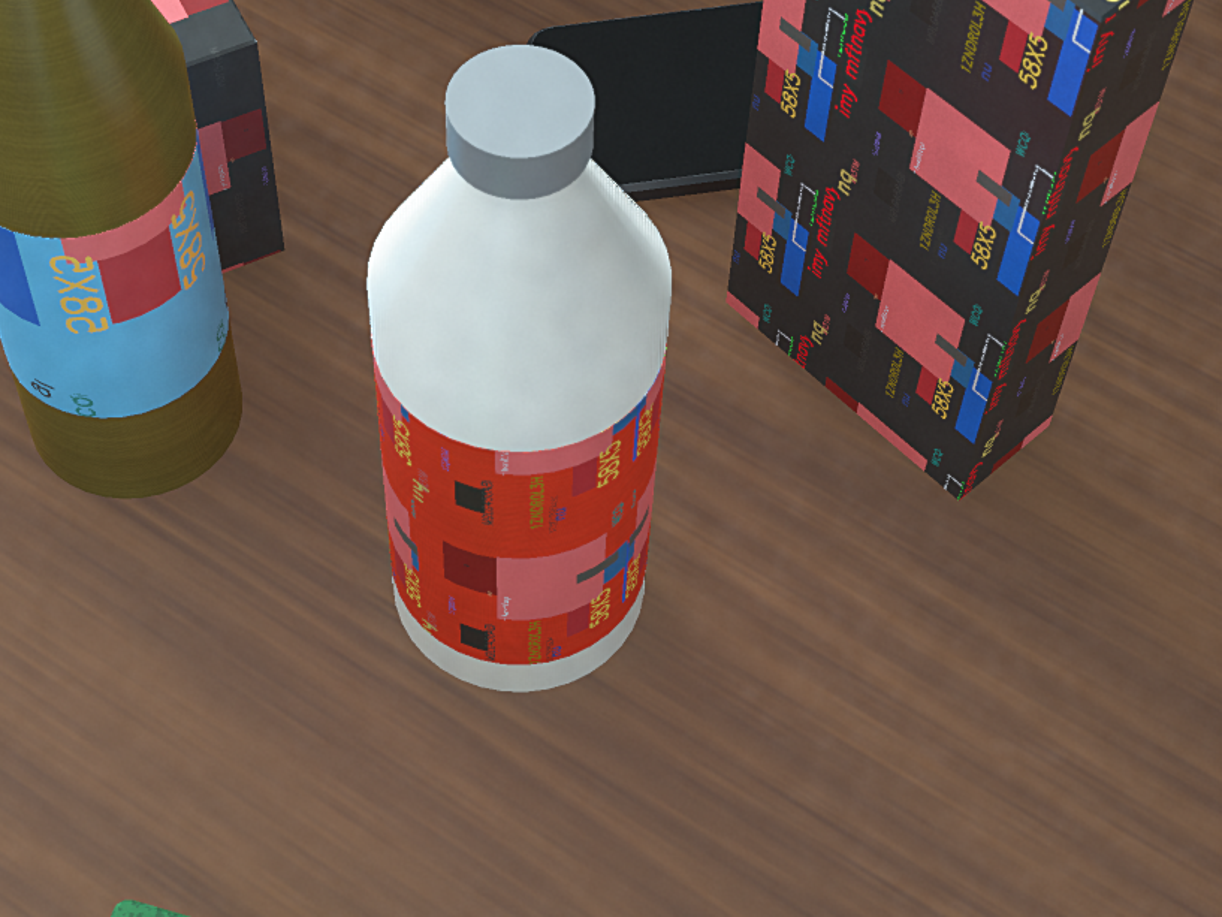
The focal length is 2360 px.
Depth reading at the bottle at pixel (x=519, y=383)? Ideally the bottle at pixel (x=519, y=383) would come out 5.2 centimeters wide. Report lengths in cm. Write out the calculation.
Real size ≈ 6.5 cm
Edges: (372, 355), (663, 380)
Apparent size = √((663 - 372)² + (380 - 355)²) = 292 px
Depth = focal length · real size / apparent size = 2360 · 6.5 / 292 = 52.5 cm
